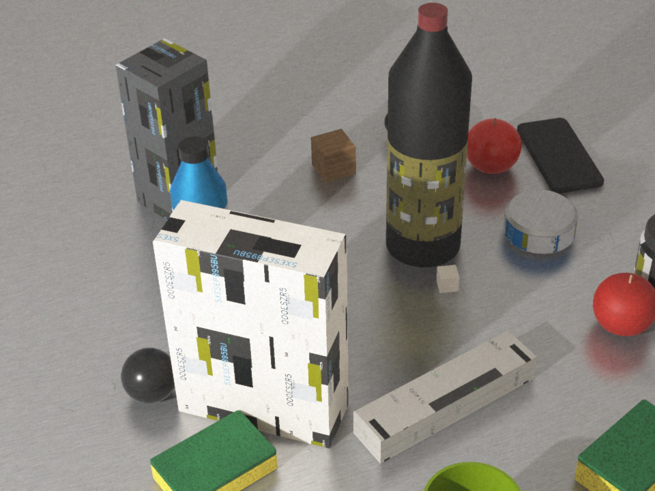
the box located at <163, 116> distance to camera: 1353 millimeters
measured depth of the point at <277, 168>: 1538 millimeters
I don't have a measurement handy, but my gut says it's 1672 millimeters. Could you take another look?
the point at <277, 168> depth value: 1538 millimeters
